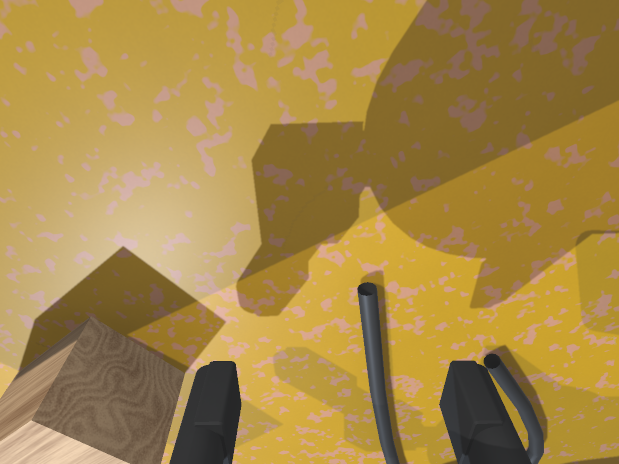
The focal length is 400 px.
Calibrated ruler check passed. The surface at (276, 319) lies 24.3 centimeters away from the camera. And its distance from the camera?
24.3 centimeters
